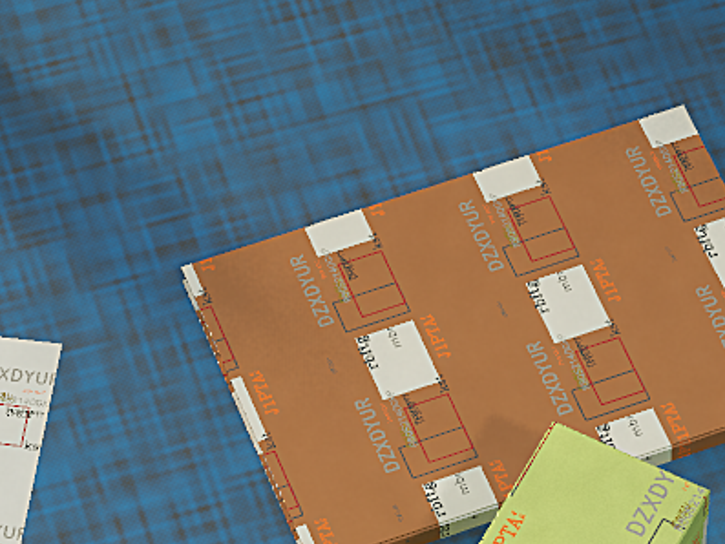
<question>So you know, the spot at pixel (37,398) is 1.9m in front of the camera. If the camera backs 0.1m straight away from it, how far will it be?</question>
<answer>2m</answer>
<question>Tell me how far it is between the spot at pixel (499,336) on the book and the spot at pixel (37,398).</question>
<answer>about 0.2m</answer>
